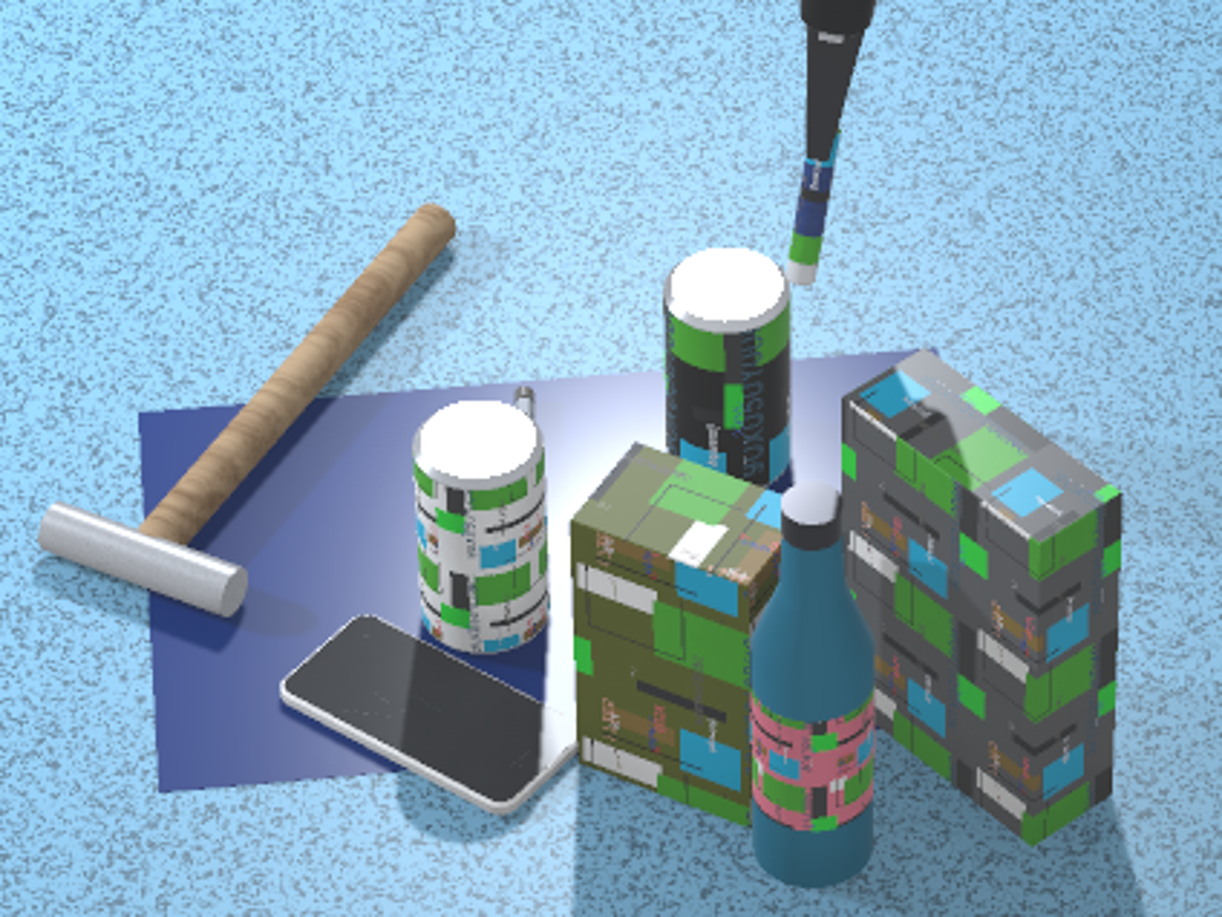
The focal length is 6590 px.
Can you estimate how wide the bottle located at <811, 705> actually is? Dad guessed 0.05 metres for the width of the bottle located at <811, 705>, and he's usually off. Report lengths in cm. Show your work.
Distance from the camera: about 318.2 cm
Edges: (753, 684), (871, 684)
Size in the image = 871 - 753 = 118 px
True size = distance from the camera * size in the image / focal length = 318.2 * 118 / 6590 = 5.7 cm
